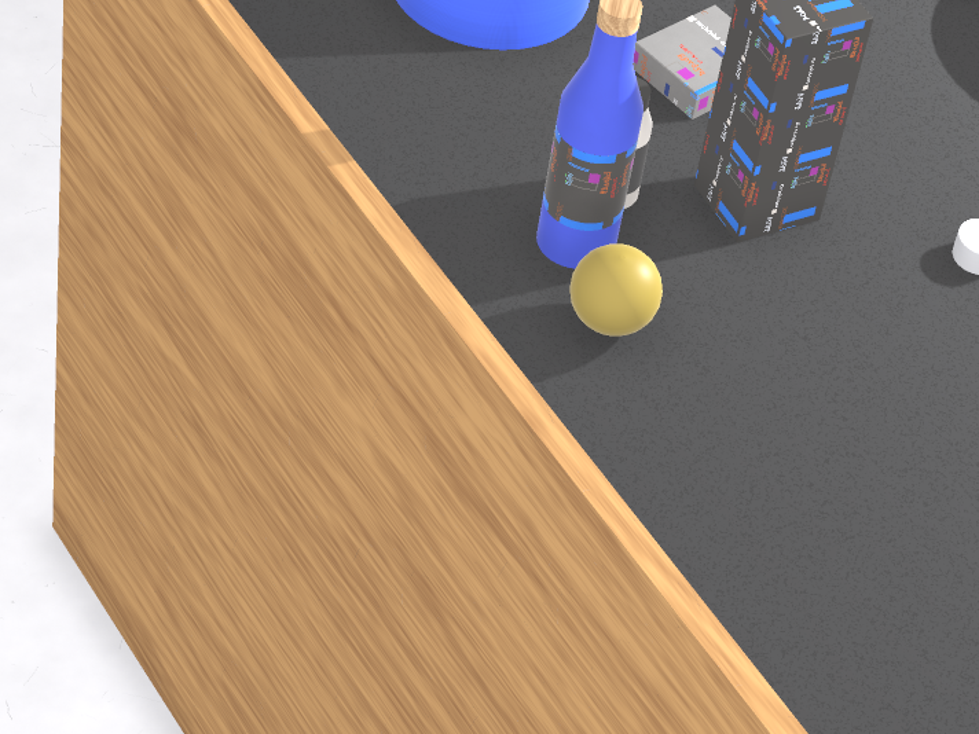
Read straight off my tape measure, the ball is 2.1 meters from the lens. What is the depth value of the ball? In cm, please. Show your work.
Depth ≈ 210.0 cm (given)
Answer: 210.0 cm
